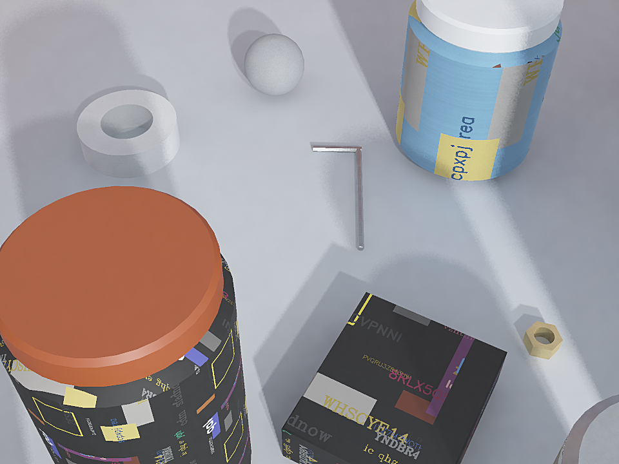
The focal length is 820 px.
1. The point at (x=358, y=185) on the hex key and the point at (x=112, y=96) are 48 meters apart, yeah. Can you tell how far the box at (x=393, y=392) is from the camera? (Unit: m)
0.369 meters
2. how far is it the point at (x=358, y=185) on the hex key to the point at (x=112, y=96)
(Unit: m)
About 0.166 meters, going by the photo. Is 48 meters a typo?
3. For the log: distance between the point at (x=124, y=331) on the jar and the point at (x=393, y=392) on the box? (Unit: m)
0.159 meters
